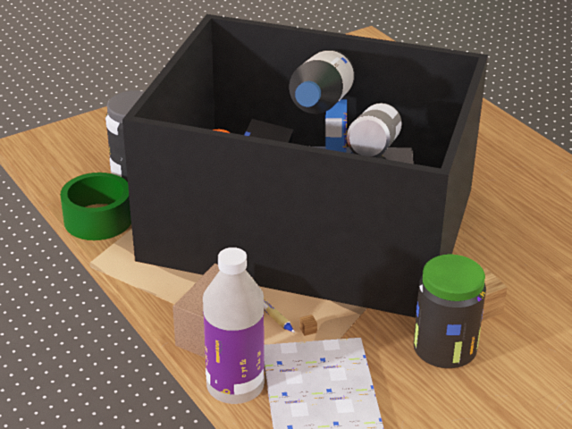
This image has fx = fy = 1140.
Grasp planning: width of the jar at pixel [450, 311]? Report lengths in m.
0.07

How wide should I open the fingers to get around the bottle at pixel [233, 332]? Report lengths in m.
0.07

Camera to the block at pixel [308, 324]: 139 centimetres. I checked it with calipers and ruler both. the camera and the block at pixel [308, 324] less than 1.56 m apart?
Yes.

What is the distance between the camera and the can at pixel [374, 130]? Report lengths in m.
1.38

